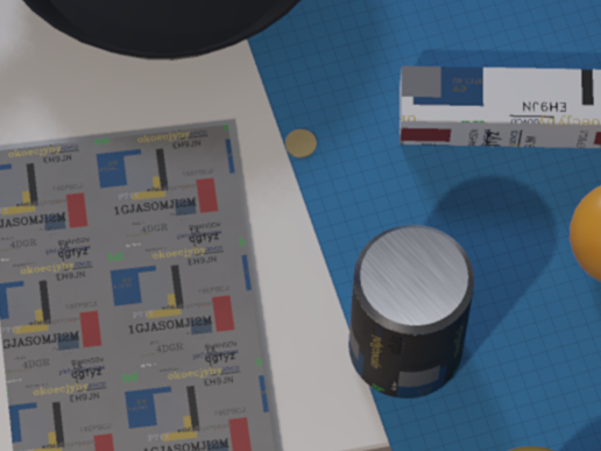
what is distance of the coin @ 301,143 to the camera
1.9 m
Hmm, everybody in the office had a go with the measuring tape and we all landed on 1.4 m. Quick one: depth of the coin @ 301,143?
1.4 m
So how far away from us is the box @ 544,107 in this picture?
1.38 m
